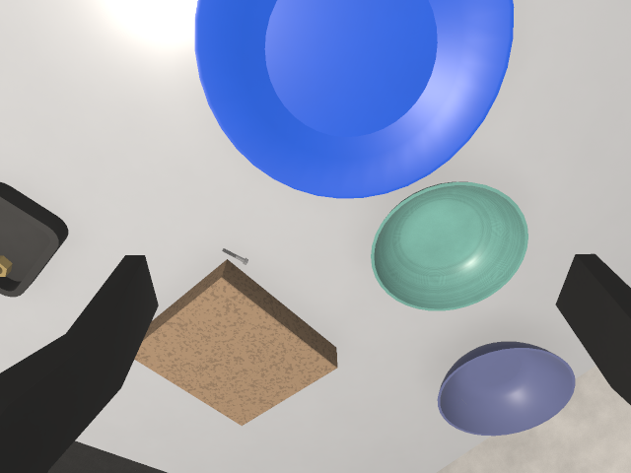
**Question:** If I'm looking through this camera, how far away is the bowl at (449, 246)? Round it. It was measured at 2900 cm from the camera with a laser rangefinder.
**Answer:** Roughly 44 cm. The 2900 cm figure must have the wrong number or unit.

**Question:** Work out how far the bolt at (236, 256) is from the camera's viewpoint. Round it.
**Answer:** Close to 44 cm.

